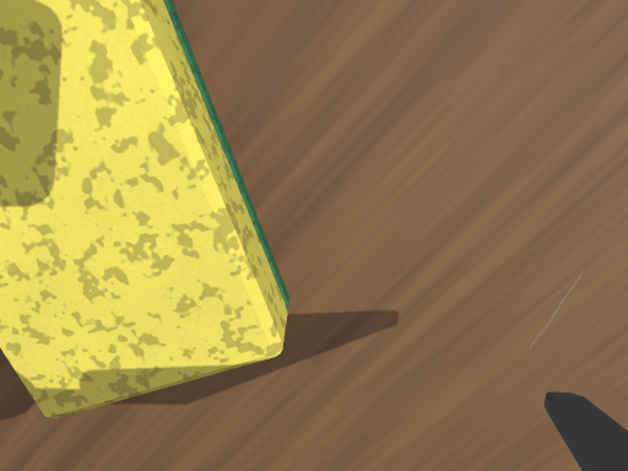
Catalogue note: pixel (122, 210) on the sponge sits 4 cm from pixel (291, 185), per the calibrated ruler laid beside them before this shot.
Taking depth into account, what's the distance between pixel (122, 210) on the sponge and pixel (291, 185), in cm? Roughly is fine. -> 4
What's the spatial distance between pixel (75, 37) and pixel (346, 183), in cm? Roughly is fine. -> 6
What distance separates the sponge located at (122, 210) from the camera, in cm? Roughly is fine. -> 9
